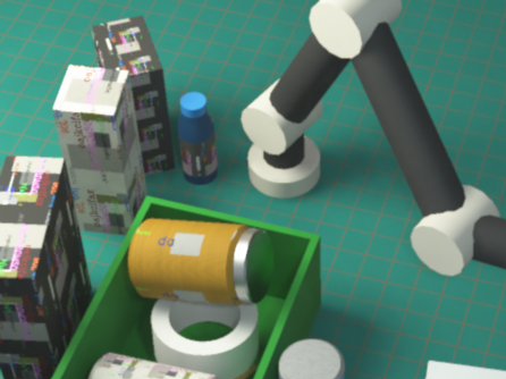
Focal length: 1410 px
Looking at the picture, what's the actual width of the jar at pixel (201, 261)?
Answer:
About 0.08 meters
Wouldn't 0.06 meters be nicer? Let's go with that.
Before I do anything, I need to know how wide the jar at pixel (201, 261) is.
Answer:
About 0.08 meters
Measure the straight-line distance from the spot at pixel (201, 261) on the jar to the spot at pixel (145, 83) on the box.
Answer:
About 0.29 meters
